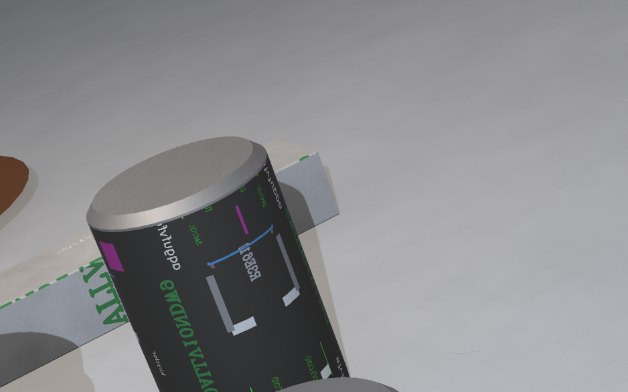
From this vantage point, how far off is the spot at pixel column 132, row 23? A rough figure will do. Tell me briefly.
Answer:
55 inches.
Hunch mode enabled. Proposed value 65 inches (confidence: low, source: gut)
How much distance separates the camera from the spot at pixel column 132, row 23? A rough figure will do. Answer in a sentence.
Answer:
Its depth is about 55 inches.
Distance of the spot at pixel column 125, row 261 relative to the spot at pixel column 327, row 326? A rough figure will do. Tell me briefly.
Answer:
Roughly 3 inches in a straight line.
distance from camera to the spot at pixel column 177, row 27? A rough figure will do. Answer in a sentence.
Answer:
It's 52 inches away.
